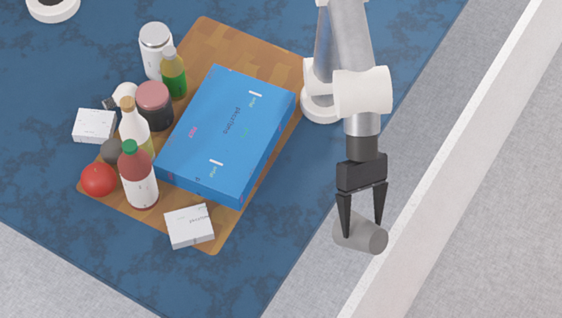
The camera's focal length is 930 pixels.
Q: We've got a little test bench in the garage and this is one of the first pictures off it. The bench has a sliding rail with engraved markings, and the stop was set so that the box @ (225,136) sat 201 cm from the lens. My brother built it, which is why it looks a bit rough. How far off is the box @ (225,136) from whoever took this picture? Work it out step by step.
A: Distance from the camera ~ 201.0 cm, as given
No estimate is needed, so the answer is 201.0 cm.
